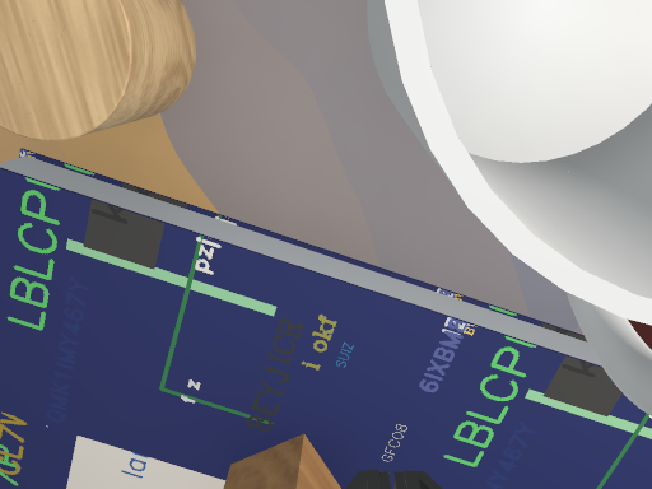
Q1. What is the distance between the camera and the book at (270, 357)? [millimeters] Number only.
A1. 150

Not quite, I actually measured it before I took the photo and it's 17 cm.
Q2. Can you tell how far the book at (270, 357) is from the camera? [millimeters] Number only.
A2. 170

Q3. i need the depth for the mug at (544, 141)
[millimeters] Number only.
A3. 160

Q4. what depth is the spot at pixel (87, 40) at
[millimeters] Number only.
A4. 115

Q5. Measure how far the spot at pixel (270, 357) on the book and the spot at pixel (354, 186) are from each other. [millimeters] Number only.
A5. 62

